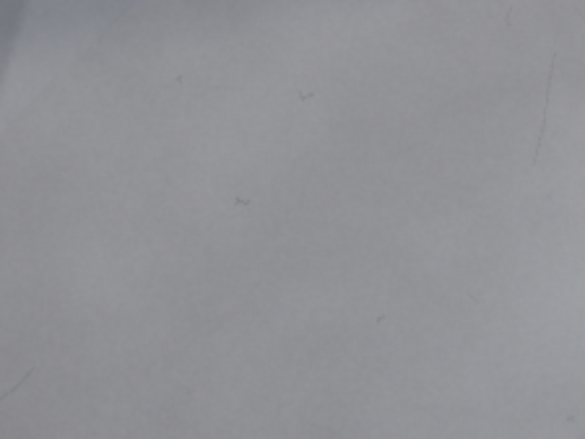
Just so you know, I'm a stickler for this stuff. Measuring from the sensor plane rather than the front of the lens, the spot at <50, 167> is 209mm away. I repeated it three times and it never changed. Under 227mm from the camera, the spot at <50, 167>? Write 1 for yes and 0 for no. 1
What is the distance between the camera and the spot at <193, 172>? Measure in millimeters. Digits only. 206
